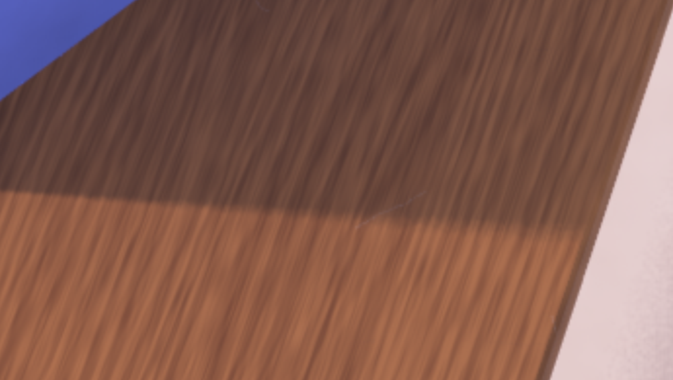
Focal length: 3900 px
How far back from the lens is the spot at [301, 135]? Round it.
Around 141 cm.
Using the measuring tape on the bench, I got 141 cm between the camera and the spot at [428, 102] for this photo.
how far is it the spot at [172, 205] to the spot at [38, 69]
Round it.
Around 7 cm.
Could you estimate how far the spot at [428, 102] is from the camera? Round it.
141 cm.
